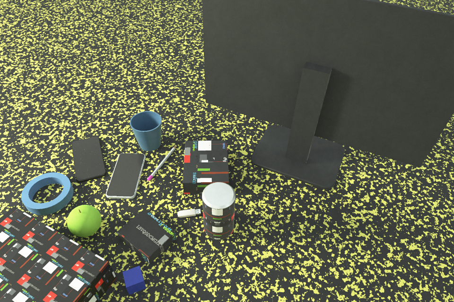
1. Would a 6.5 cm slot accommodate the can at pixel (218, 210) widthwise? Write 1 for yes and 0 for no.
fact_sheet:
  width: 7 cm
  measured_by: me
0
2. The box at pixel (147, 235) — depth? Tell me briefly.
It's 82.7 cm away.
